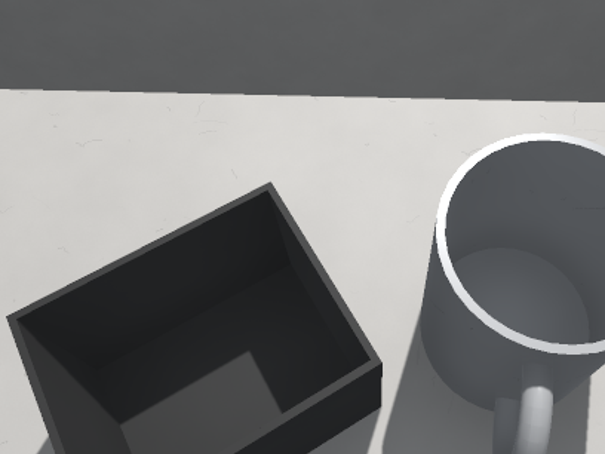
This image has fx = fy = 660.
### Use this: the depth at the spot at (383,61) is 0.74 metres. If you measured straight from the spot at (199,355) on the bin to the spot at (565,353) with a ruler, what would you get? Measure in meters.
0.145 metres

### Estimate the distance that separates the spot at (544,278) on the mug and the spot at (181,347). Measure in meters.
0.146 metres

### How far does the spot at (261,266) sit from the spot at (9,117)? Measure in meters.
0.15 metres

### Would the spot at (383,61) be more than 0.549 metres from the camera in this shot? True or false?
true

